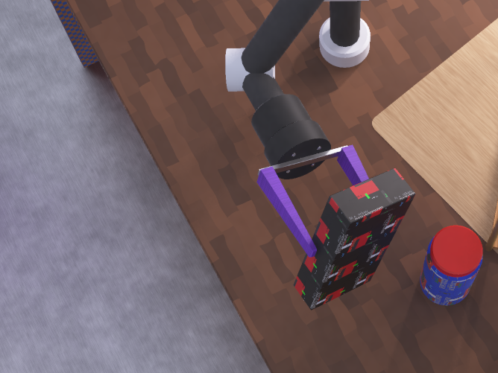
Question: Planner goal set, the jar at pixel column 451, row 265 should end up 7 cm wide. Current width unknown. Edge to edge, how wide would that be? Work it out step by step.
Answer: Depth ≈ 113.3 cm
Endpoints: (425, 256), (476, 273)
Size in the image = √((476 - 425)² + (273 - 256)²) = 54 px
Focal length ≈ 980 px
Physical size = depth × size in the image / focal length = 113.3 × 54 / 980 = 6.2 cm
